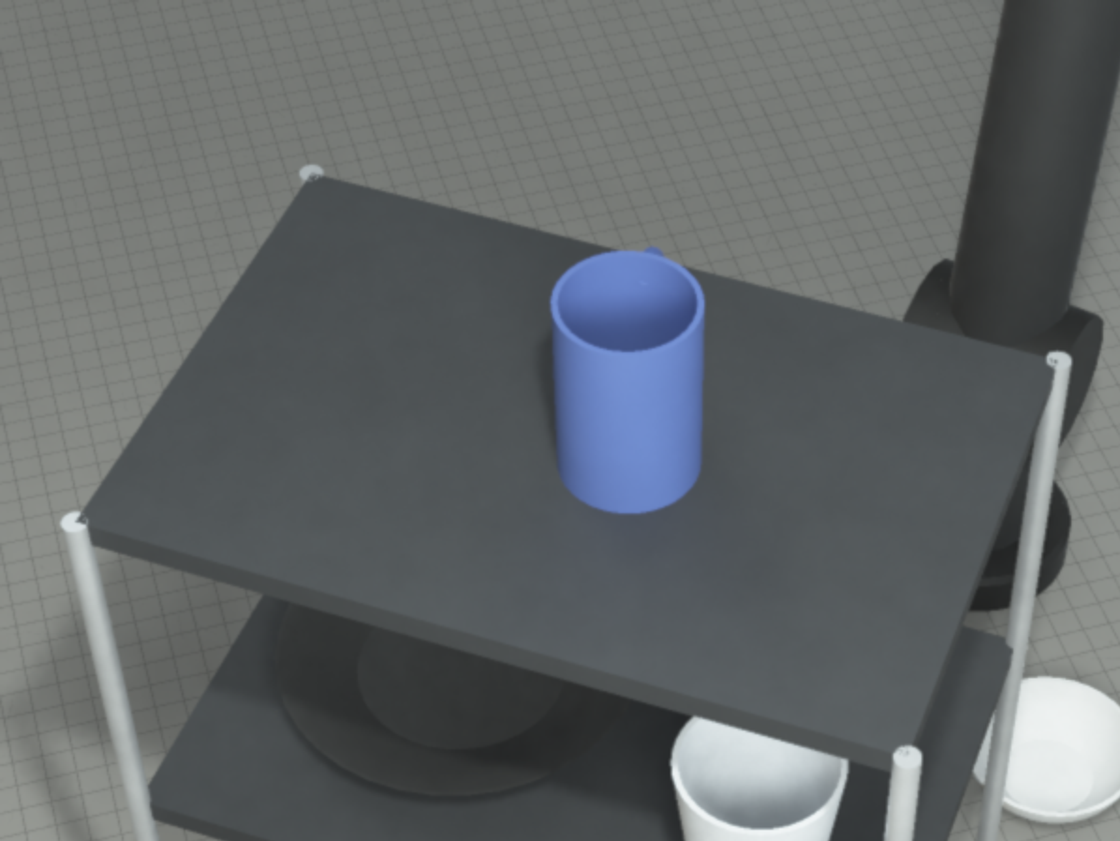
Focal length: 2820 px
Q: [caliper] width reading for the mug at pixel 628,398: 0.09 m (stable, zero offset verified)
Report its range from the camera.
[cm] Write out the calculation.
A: Physical size = 9.0 cm (from the question)
Opposite edges: (555, 380), (701, 380)
Size in pixels = 701 − 555 = 146 px
Depth = focal length × physical size / size in pixels = 2820 × 9.0 / 146 = 173.8 cm
